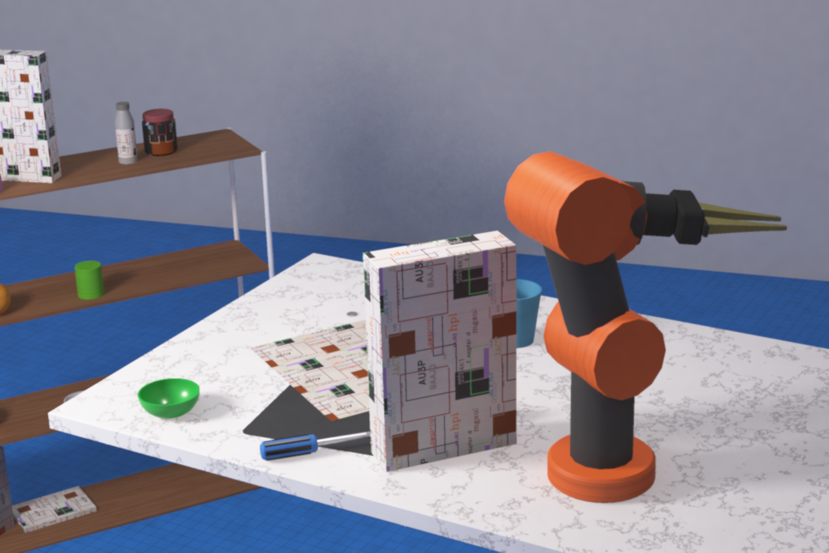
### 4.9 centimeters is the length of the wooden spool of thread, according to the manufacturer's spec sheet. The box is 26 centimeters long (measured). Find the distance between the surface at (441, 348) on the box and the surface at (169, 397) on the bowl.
About 41 centimeters.

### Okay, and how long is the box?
26 centimeters.

